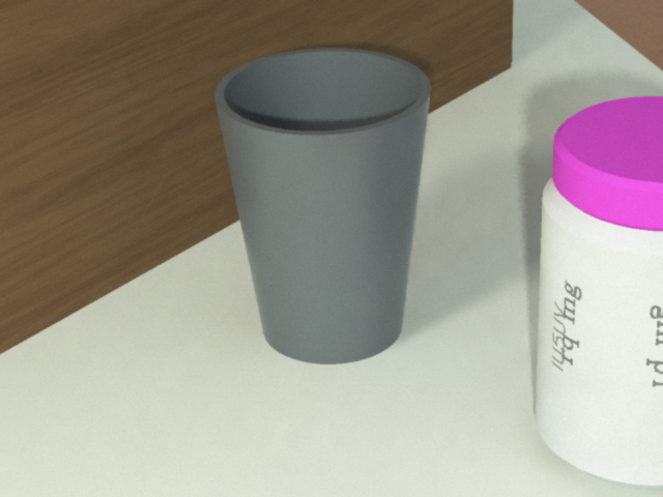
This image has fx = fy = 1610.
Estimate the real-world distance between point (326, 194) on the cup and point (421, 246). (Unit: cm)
about 11.8 cm
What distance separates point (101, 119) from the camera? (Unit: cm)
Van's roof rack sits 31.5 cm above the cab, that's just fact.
about 56.8 cm
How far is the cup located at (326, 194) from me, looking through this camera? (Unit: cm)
about 51 cm
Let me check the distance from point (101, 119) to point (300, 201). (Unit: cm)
about 9.6 cm
